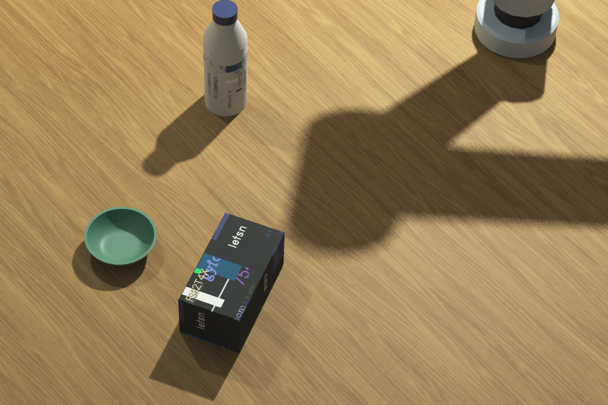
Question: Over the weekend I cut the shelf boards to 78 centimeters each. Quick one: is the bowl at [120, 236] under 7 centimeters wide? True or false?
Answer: False

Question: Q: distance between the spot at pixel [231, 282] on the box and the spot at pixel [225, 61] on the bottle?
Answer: About 30 centimeters

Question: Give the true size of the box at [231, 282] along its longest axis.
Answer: About 14 centimeters

